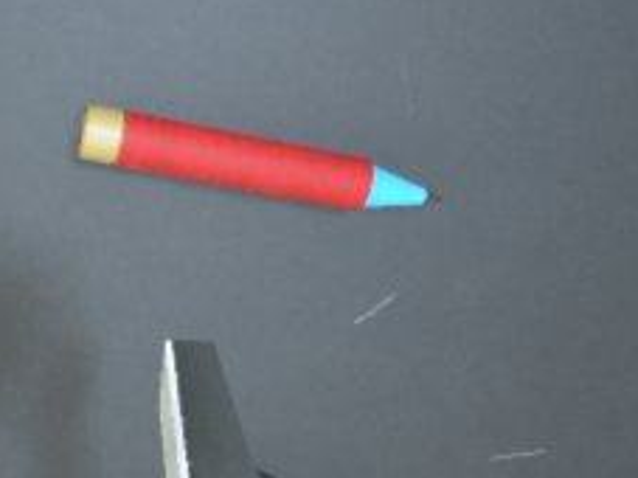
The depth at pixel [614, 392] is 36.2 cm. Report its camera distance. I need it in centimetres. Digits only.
36.2
